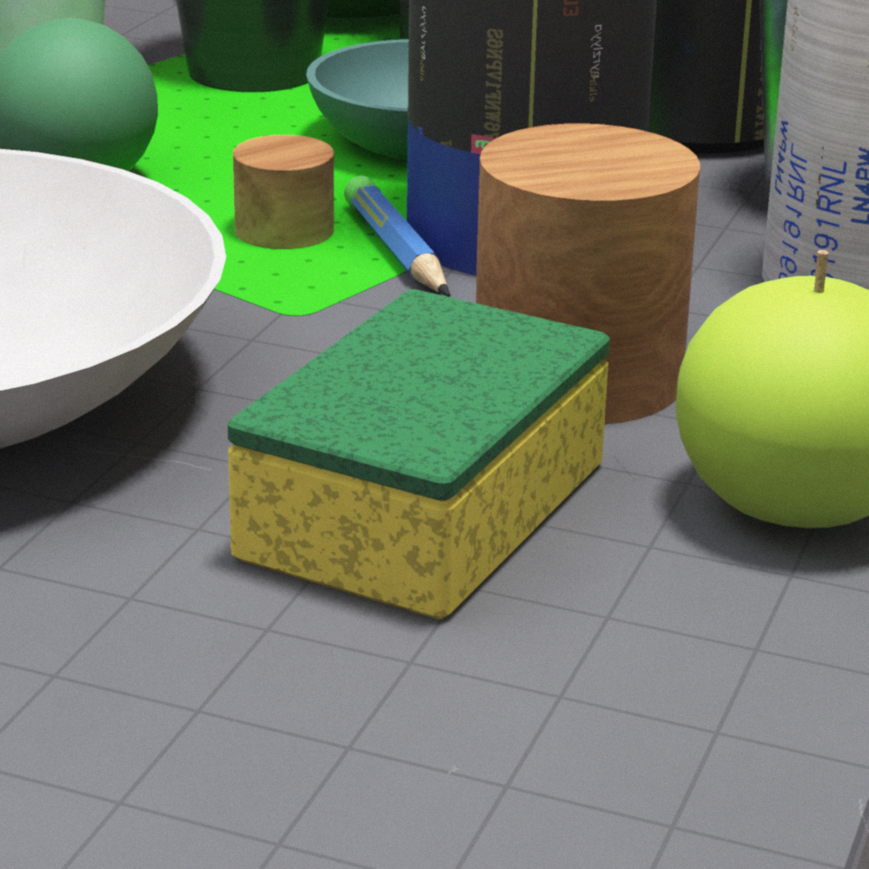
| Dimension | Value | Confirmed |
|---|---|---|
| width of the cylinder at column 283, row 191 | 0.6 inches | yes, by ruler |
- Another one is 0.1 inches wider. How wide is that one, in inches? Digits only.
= 0.7
